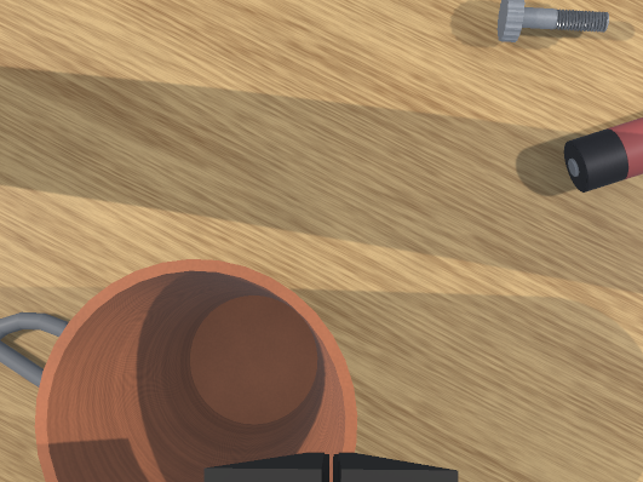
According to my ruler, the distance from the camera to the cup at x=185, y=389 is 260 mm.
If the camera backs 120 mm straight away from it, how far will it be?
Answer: 380 mm
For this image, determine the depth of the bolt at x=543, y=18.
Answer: 257 mm
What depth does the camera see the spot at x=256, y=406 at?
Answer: 268 mm
